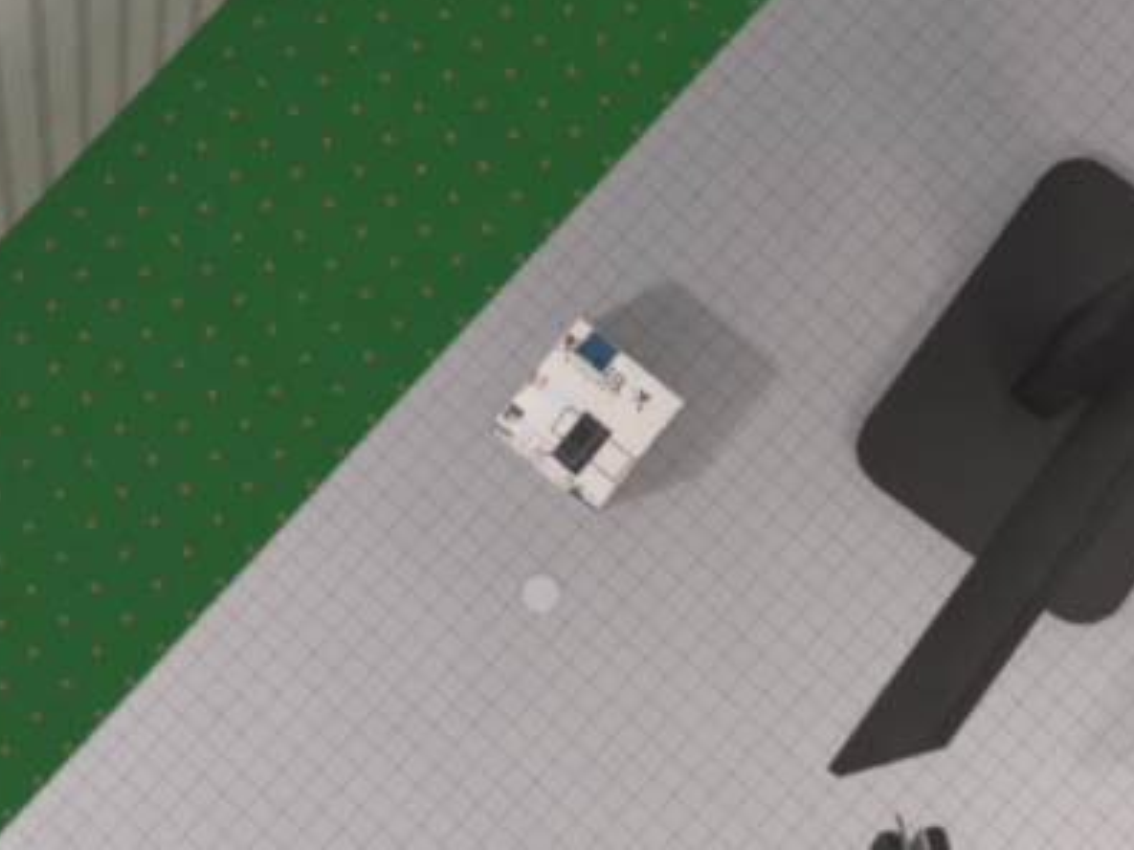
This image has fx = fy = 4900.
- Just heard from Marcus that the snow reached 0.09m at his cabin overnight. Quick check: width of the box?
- The physical width of the box comes out to 0.07m.
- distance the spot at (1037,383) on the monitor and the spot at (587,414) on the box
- A straight line from the spot at (1037,383) on the monitor to the spot at (587,414) on the box would be 0.24m long.
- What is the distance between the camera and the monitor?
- The monitor has a depth from the camera of 2.61m.
